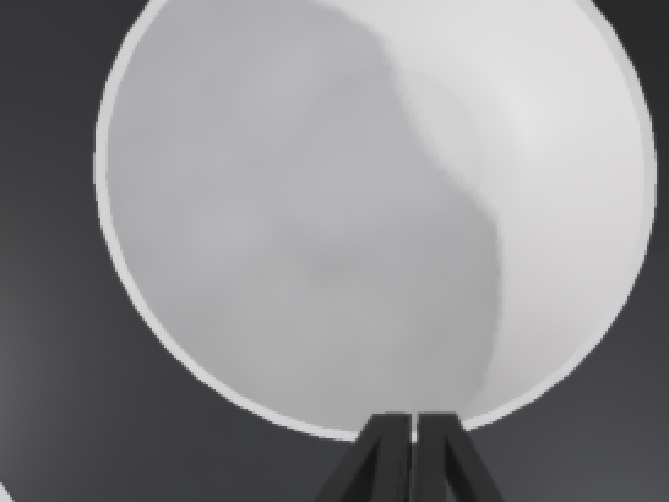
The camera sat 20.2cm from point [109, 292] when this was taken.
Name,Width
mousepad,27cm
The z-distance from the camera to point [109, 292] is 20.2cm.
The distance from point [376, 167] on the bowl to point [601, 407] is 8.8cm.
